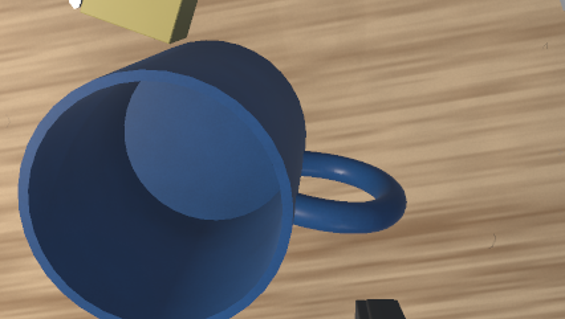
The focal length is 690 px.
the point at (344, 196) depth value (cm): 29.2
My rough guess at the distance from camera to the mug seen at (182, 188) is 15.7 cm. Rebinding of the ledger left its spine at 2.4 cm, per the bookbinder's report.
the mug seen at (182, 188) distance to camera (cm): 29.2
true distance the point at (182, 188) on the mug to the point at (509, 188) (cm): 13.7
